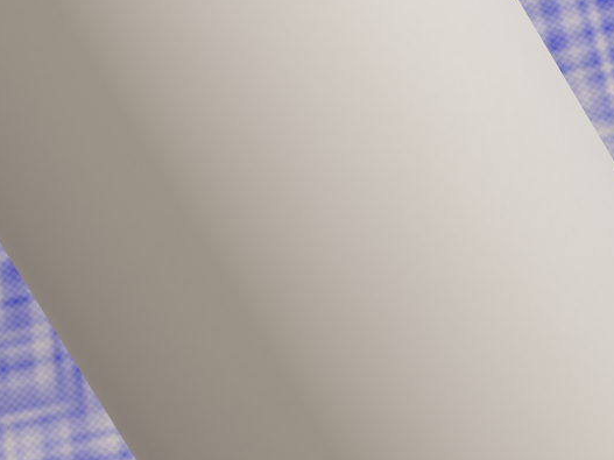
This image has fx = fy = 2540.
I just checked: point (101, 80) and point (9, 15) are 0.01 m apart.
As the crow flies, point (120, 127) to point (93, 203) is 0.008 m.
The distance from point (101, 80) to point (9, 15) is 0.01 m.
